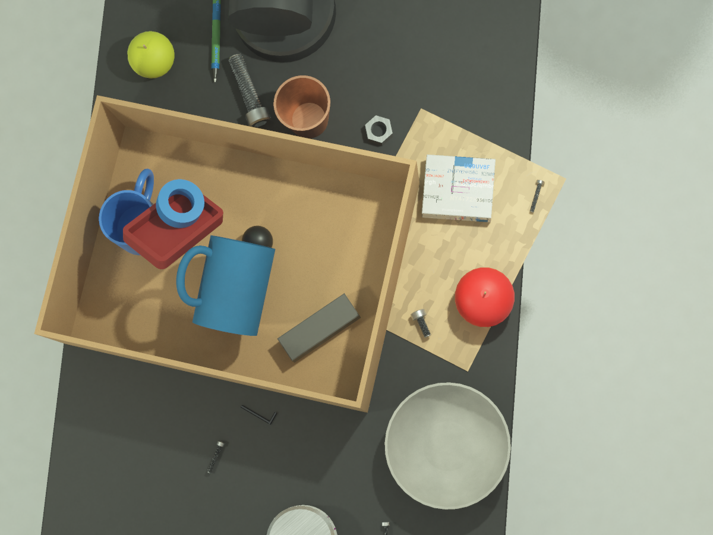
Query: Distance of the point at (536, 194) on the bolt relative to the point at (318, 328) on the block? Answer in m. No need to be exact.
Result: 0.3
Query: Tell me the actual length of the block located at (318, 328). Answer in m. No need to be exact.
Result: 0.1
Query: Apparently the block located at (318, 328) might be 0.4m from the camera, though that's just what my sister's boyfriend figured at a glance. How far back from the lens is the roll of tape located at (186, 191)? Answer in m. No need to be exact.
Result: 1.6
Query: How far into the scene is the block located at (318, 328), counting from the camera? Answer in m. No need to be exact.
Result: 1.6
